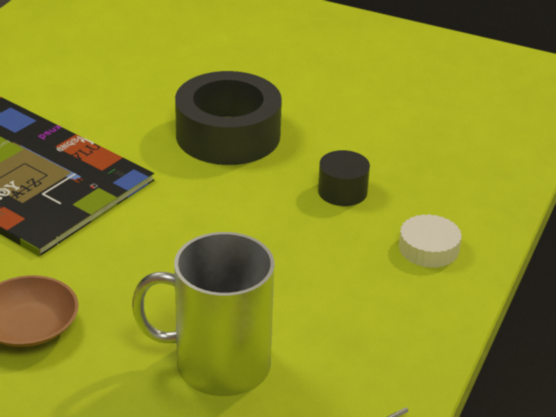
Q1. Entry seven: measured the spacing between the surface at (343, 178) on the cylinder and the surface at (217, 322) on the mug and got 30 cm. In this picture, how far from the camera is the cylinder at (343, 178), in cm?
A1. Roughly 123.9 cm.

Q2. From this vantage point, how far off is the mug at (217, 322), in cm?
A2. Roughly 99 cm.

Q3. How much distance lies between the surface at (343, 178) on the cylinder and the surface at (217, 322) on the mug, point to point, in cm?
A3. 30 cm.

